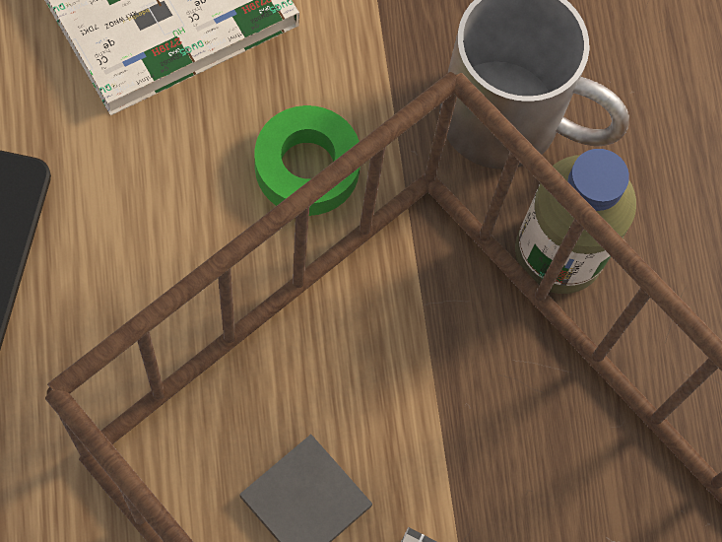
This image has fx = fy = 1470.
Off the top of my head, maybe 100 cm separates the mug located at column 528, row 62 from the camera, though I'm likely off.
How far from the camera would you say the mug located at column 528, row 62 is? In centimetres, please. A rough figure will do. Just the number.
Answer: 90
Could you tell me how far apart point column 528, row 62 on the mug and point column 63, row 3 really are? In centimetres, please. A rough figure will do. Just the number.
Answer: 28
